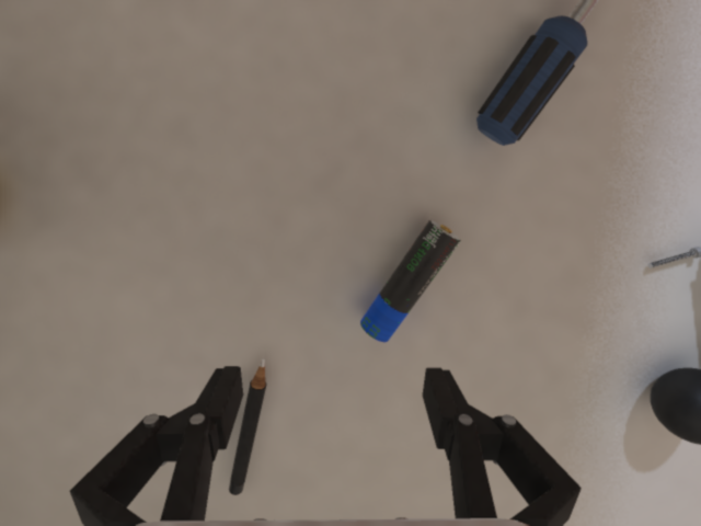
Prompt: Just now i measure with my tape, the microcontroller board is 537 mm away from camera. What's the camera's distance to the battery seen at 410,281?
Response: 185 mm

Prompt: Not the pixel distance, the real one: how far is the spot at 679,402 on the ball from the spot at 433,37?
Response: 235 mm

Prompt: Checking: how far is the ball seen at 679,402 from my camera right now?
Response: 215 mm

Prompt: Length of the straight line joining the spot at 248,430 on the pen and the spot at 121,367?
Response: 80 mm

